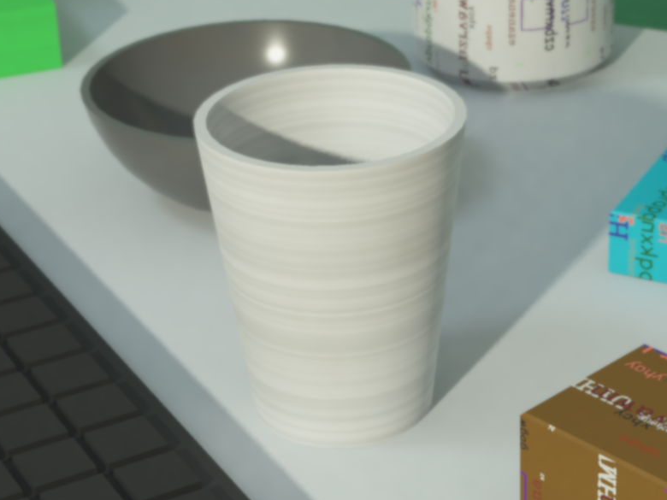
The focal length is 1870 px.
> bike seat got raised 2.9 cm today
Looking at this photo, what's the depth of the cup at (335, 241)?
Estimated at 45.4 cm.
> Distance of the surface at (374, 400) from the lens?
Around 48.3 cm.
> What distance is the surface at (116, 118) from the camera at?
Estimated at 63.5 cm.
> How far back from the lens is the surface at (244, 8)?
Depth: 79.8 cm.
